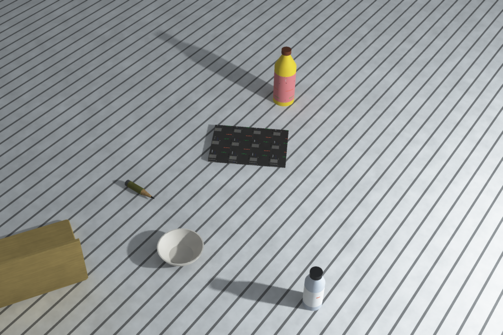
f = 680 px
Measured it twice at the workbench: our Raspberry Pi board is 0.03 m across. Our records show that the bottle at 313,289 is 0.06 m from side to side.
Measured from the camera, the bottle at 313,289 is 1.98 m away.
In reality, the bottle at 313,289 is 0.06 m wide.
